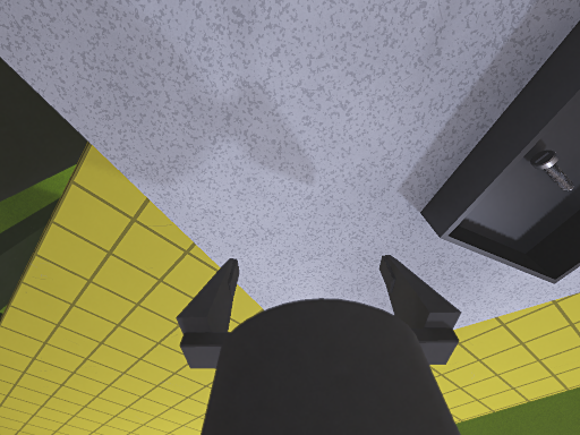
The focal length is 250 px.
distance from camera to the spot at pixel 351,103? 14.5 centimetres
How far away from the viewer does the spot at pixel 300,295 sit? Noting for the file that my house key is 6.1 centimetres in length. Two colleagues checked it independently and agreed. 23.2 centimetres
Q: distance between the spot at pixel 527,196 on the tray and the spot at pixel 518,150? 6.3 centimetres
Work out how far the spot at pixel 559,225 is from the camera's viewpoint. 18.2 centimetres
